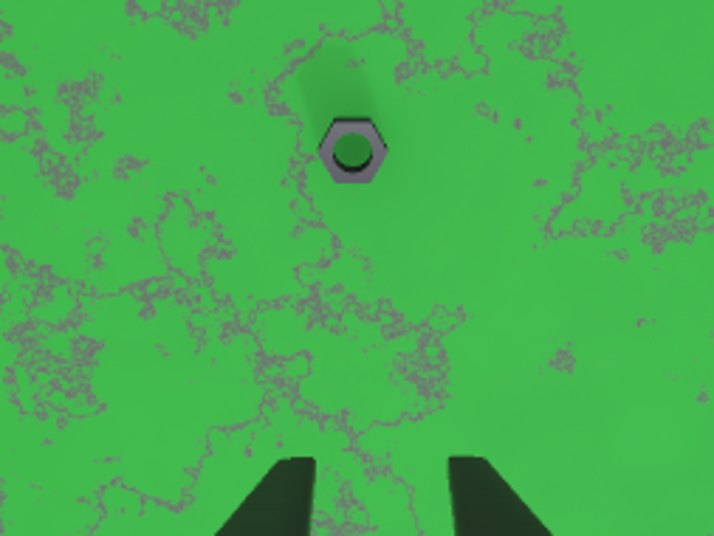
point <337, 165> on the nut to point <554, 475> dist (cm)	11.4
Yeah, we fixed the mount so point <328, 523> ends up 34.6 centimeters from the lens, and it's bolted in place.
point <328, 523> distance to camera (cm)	34.6
